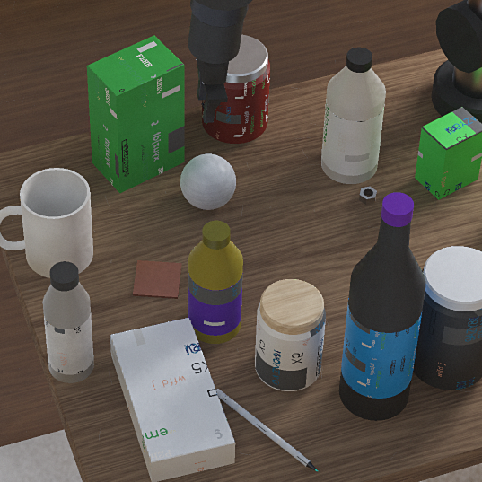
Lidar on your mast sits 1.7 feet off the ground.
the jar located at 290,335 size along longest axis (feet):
0.4
